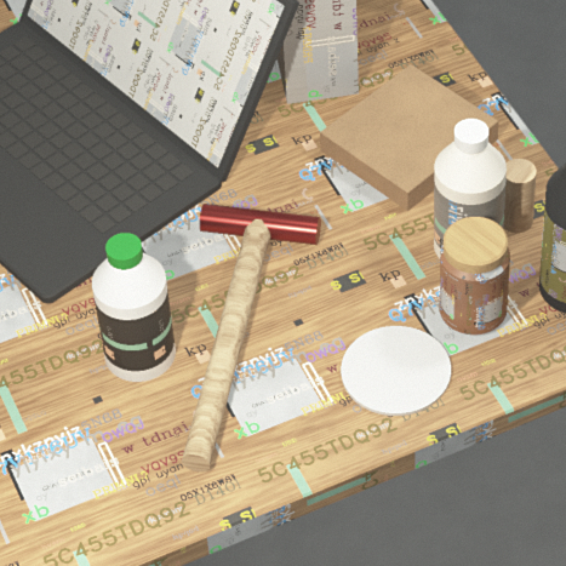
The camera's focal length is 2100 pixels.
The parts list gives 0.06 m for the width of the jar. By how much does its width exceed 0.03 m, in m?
It works out to 0.03 m.
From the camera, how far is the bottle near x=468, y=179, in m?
The camera is separated from the bottle near x=468, y=179 by 1.88 m.
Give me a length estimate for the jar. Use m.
Along its longest axis, the jar measures 0.11 m.
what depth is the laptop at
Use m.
Along the camera's viewing axis, the laptop is 2.11 m out.
